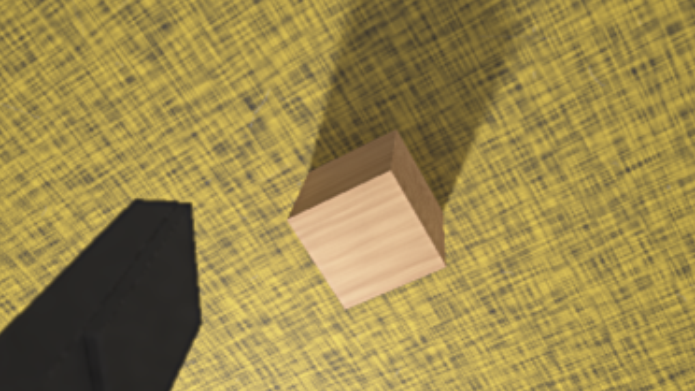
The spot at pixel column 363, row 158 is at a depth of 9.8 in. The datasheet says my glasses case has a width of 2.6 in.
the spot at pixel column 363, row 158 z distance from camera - 9.8 in
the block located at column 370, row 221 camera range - 9 in
